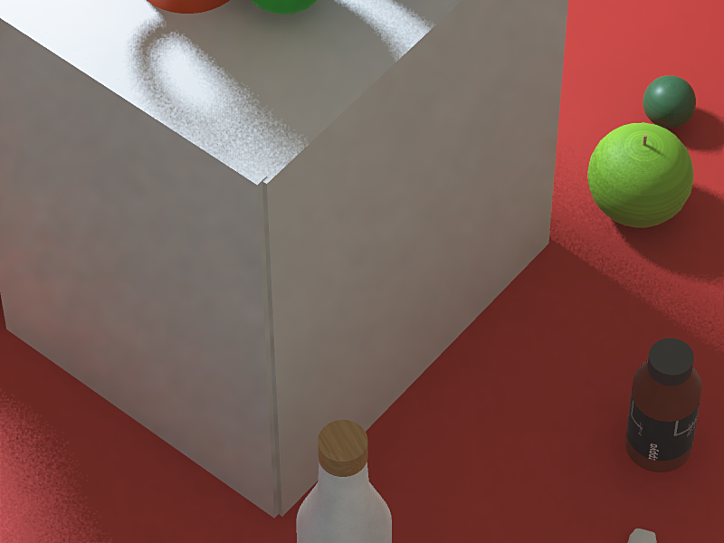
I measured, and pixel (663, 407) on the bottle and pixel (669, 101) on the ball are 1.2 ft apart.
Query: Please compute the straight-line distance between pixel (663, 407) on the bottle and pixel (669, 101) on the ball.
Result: 1.2 ft, as you mentioned.
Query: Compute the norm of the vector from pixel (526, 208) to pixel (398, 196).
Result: 0.8 ft
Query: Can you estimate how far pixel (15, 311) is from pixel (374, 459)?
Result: Straight line: 1.1 ft.
